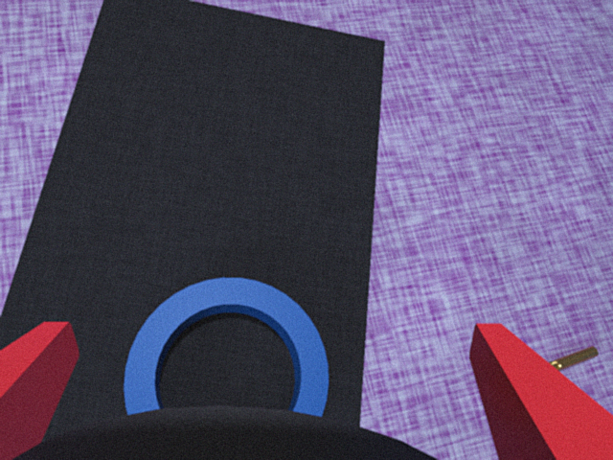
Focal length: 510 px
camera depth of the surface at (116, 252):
303 millimetres
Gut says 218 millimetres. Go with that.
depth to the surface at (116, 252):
303 millimetres
